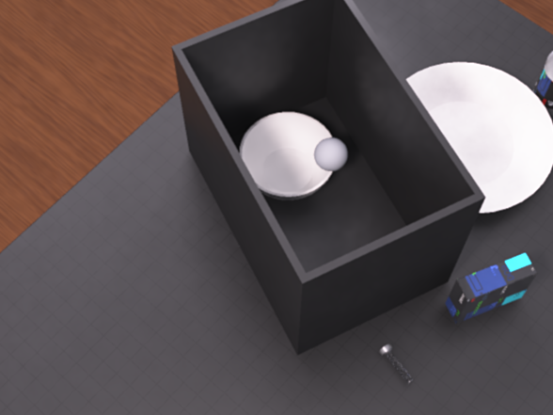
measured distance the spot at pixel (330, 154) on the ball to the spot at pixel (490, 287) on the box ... 9 in
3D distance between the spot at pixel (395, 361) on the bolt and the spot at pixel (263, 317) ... 6 in
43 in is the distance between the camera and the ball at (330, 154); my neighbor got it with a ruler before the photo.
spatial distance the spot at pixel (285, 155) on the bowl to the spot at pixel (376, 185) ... 5 in
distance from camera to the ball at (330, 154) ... 43 in
